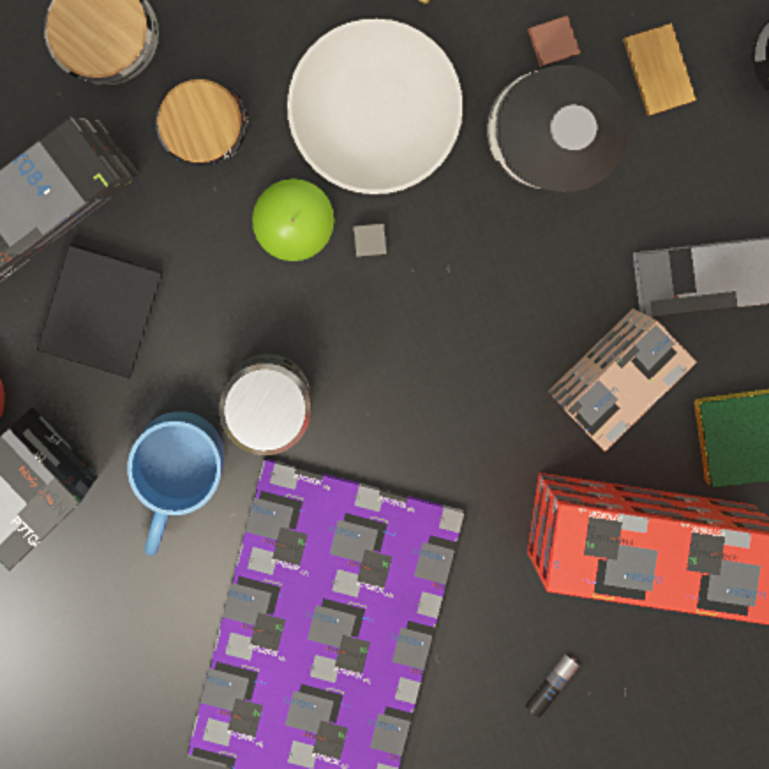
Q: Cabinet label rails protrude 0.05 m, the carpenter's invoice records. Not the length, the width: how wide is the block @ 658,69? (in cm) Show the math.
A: Depth ≈ 246.9 cm
Endpoints: (635, 77), (683, 61)
Size in the image = √((683 - 635)² + (77 - 61)²) = 51 px
Focal length ≈ 3260 px
True size = depth · size in the image / focal length = 246.9 · 51 / 3260 = 3.9 cm
